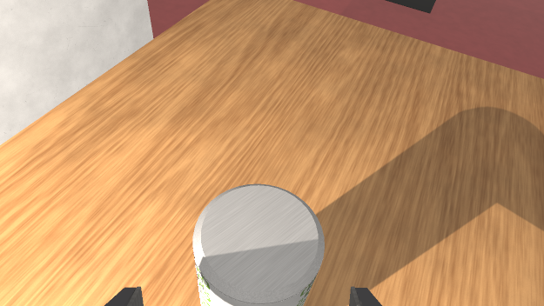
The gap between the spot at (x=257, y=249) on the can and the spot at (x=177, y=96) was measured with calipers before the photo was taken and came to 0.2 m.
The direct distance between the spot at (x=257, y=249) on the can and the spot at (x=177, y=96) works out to 0.2 m.
